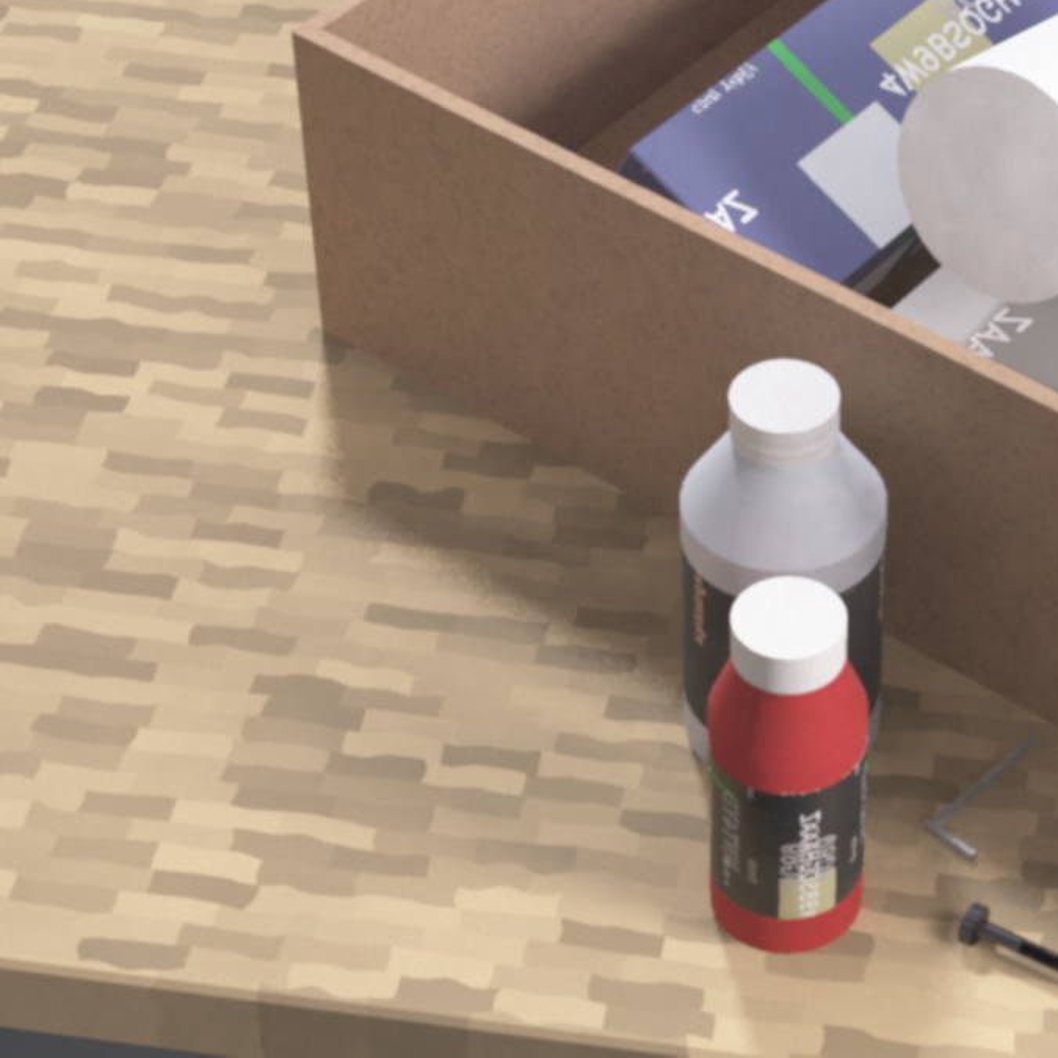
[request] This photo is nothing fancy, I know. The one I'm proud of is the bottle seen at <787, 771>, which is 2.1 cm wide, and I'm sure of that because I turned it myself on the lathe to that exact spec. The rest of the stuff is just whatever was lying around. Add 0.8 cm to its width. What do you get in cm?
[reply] 2.9
